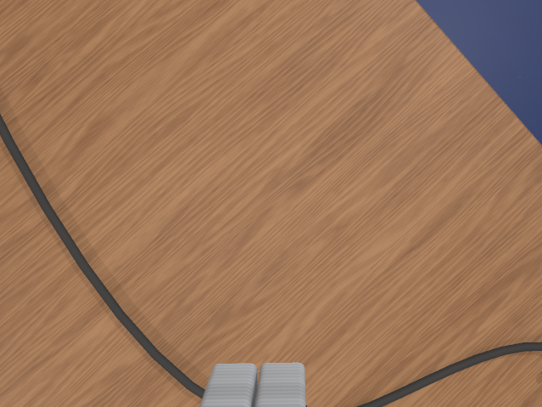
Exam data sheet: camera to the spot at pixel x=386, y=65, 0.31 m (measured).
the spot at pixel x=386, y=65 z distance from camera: 0.31 m.
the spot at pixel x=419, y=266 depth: 0.31 m.
